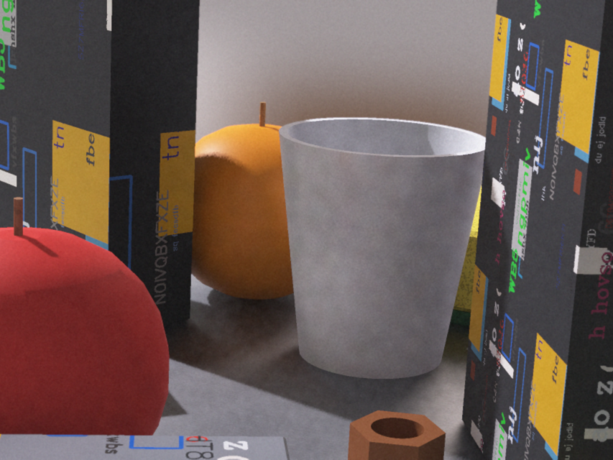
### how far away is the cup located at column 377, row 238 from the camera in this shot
47.3cm

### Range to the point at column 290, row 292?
56.8cm

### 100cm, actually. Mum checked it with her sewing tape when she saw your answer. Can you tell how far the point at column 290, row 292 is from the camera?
100cm

